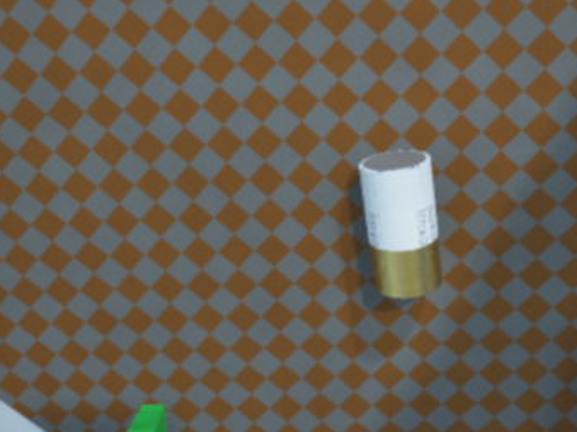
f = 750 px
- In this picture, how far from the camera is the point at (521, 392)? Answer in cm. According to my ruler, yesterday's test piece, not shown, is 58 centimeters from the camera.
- Roughly 31.6 centimeters from the viewpoint.
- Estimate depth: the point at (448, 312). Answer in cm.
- The camera is 30.5 centimeters from the point at (448, 312).
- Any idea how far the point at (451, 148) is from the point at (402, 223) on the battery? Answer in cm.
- Approximately 3.9 centimeters.
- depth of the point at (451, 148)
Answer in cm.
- The point at (451, 148) sits about 28.1 centimeters away.
